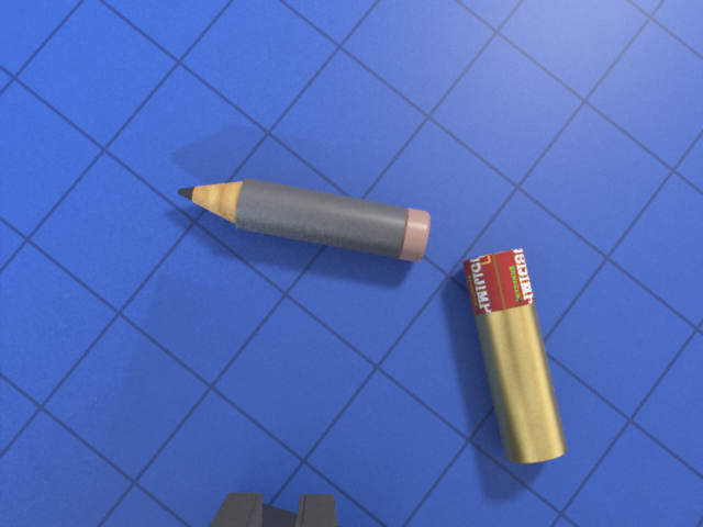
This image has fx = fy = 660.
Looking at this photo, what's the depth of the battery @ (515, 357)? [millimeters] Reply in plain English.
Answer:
I'd estimate 219 millimetres.
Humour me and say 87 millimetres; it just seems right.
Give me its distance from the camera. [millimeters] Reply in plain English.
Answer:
219 millimetres or so.
